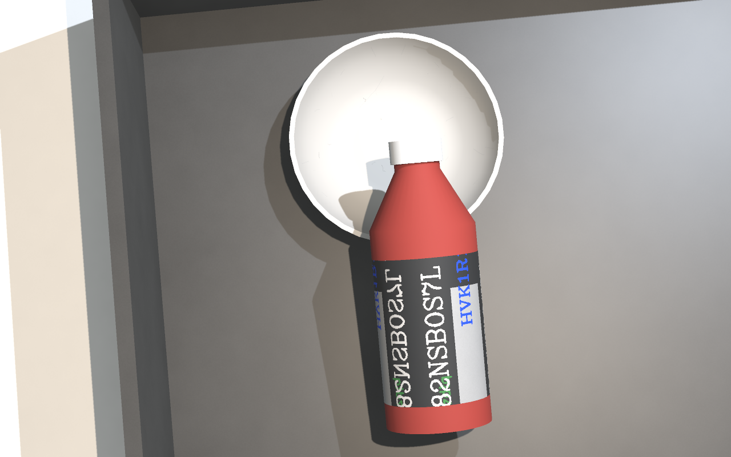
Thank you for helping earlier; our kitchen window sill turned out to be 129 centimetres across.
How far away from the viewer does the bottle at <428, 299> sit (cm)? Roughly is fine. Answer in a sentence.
It's about 76 centimetres away.
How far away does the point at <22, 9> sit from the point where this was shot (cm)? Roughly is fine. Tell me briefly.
Approximately 87 centimetres.
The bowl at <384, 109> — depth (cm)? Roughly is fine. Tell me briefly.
86 centimetres, roughly.
